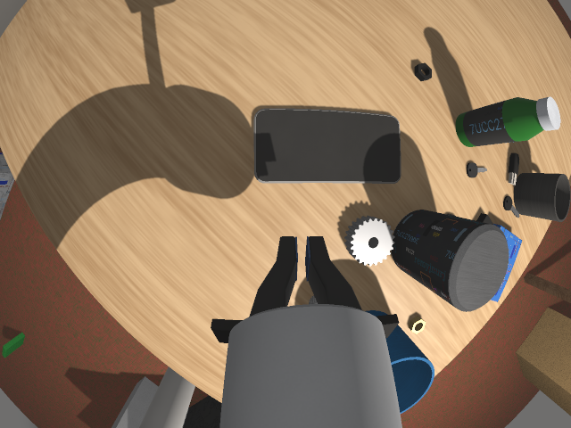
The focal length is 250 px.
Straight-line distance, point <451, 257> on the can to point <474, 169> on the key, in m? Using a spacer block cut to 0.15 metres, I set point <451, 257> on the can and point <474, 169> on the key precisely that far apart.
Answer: 0.15
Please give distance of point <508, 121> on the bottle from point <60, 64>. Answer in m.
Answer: 0.463
